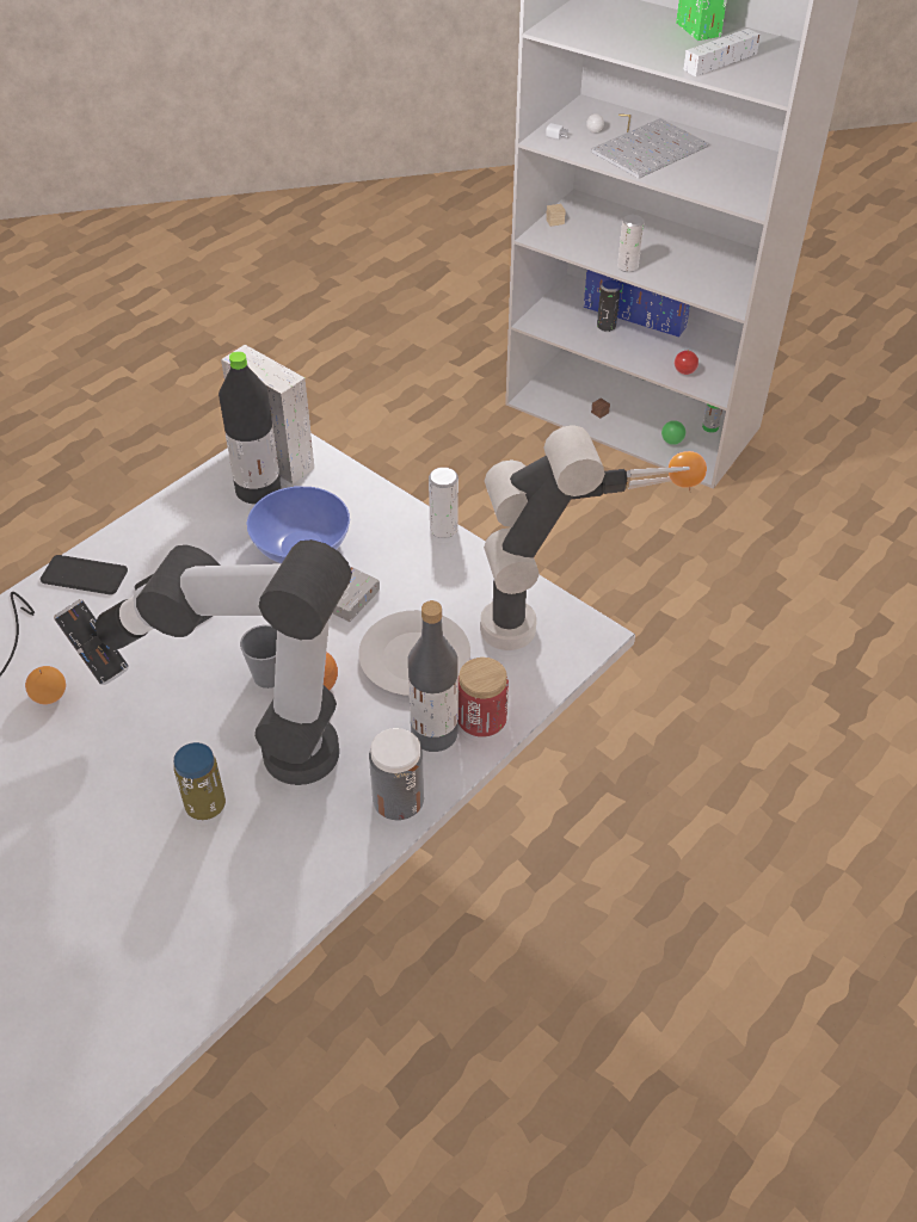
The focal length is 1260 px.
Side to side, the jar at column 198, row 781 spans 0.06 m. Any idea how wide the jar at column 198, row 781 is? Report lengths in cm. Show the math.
Actual span ~ 6.0 cm, as given
There's nothing to calculate: the width is 6.0 cm.
